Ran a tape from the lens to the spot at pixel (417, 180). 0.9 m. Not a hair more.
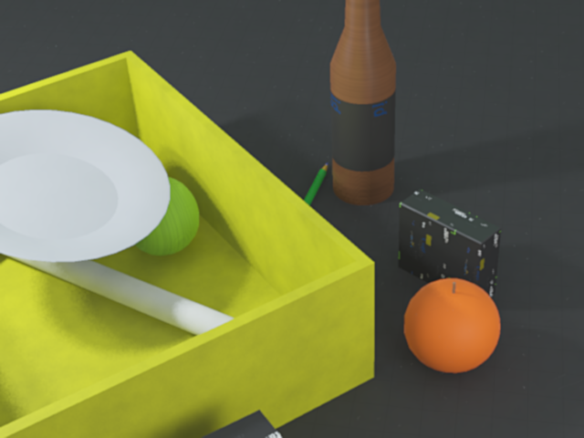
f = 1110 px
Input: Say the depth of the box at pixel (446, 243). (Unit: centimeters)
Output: 76.4 centimetres
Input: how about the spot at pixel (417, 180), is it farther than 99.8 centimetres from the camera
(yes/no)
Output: no
